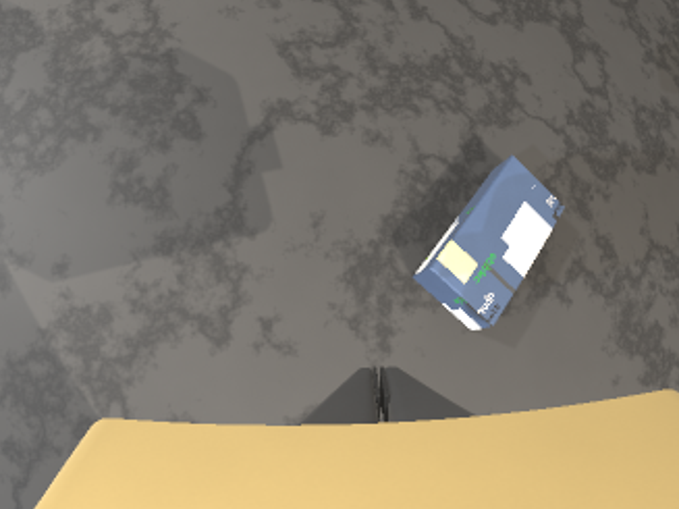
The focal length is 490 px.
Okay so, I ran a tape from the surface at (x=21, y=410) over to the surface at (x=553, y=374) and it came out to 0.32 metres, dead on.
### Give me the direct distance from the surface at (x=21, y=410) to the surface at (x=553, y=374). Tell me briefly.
Straight line: 0.32 metres.

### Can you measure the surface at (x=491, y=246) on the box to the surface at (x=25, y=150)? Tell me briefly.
I get 0.282 metres.

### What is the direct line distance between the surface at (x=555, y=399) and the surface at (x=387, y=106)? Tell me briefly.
0.223 metres

